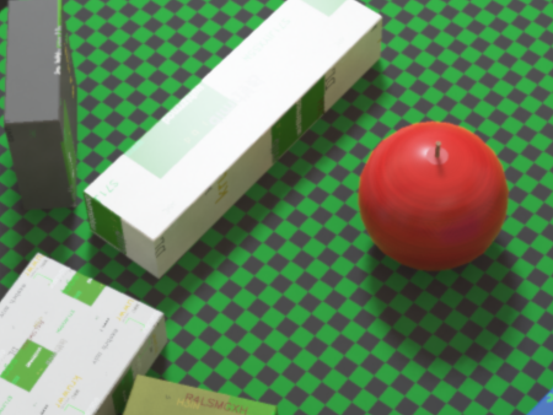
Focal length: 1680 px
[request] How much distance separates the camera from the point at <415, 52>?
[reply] 94.7 cm
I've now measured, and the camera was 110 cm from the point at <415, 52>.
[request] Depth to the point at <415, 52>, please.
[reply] 110 cm
